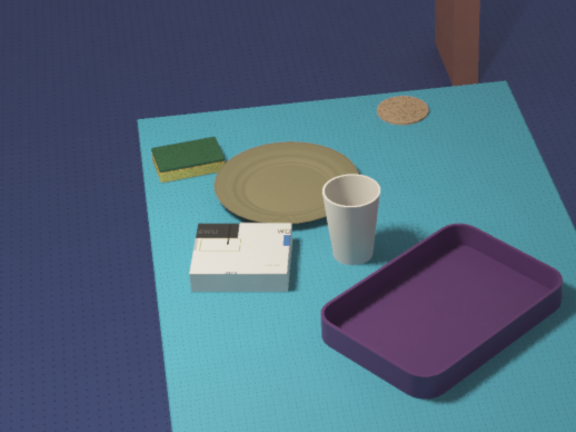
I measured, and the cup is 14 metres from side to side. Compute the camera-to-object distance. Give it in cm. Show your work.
14 metres can't be right, so I'll go by the picture.
True size ≈ 7.1 cm
Edge pixels: (327, 219), (376, 219)
Size in the image = 376 - 327 = 49 px
Focal length ≈ 1690 px
Distance from the camera = focal length · true size / size in the image = 1690 · 7.1 / 49 = 244.9 cm
